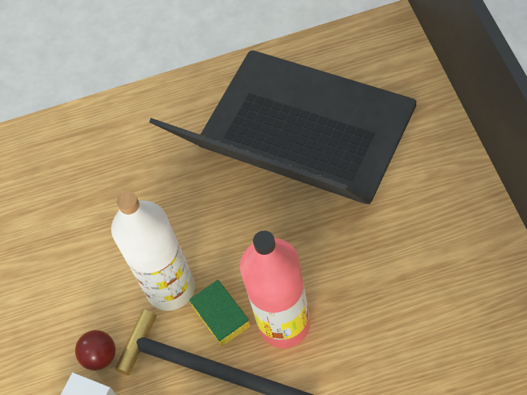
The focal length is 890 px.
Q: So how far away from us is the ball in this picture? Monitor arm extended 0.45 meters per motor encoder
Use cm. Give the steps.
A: Actual size ~ 6.4 cm
Edge pixels: (80, 364), (109, 336)
Apparent size = sqrt((109 - 80)**2 + (364 - 336)**2) = 40 px
Distance from the camera = focal length * actual size / apparent size = 890 * 6.4 / 40 = 142.4 cm
